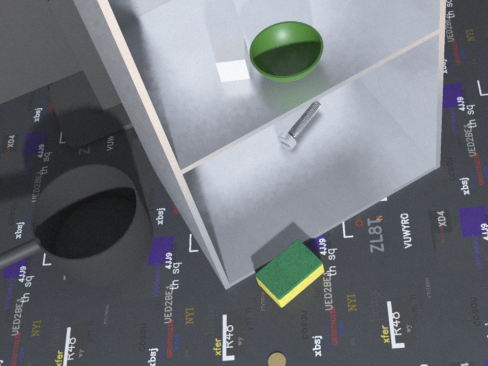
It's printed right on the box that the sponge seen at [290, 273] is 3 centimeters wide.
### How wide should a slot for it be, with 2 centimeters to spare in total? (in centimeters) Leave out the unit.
5

